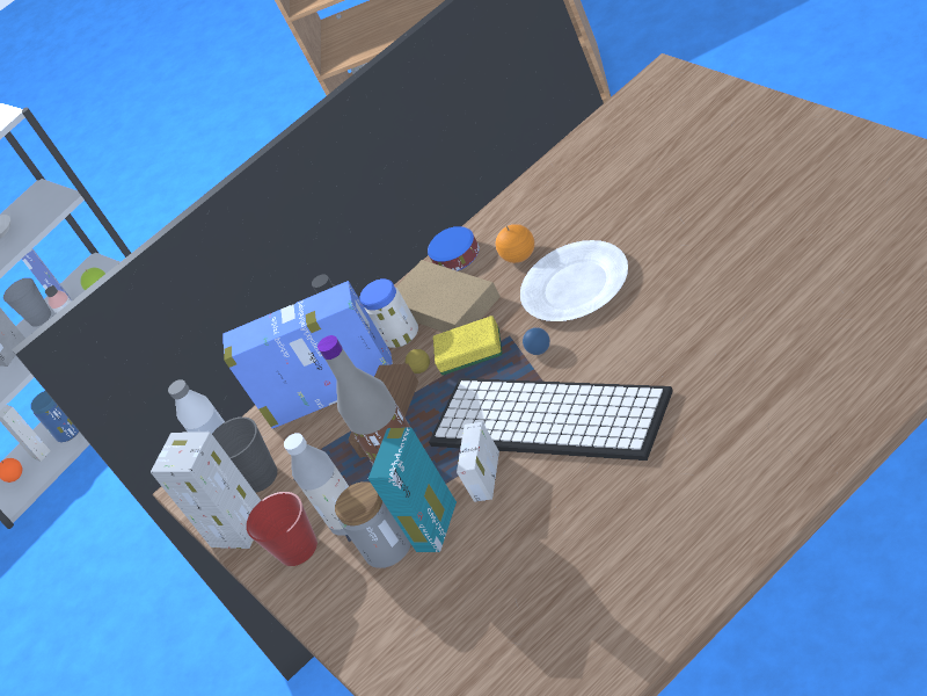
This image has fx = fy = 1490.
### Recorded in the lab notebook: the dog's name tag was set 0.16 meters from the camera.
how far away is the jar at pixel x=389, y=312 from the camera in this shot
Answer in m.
2.4 meters

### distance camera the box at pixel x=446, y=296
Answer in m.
2.5 meters

